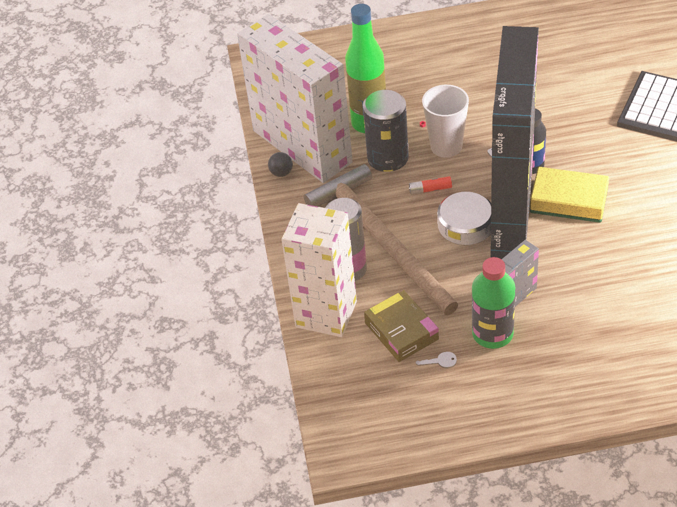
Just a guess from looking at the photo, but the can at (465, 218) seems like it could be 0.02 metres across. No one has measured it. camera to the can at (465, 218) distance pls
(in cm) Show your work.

Actual span ~ 7.9 cm
Opposite edges: (437, 218), (490, 218)
Span in pixels = 490 - 437 = 53 px
Focal length ~ 1380 px
Depth = focal length * actual span / span in pixels = 1380 * 7.9 / 53 = 205.7 cm
